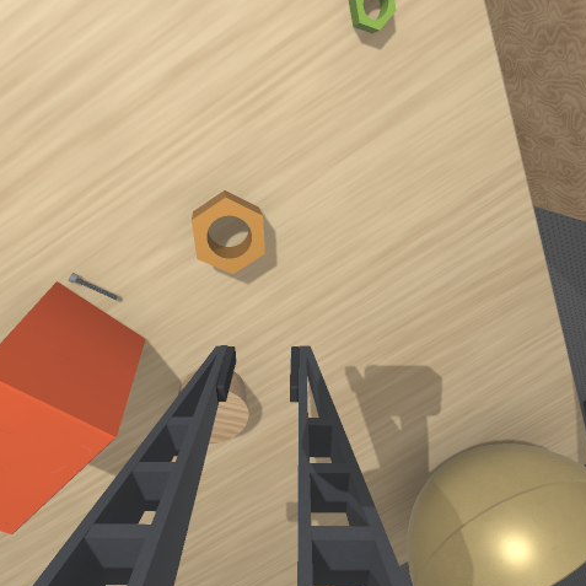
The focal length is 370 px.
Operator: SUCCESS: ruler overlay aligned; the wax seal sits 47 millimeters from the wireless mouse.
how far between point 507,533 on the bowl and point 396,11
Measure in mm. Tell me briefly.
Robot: 411 millimeters
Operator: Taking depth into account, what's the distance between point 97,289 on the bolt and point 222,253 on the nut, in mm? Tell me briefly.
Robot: It's about 66 millimeters.
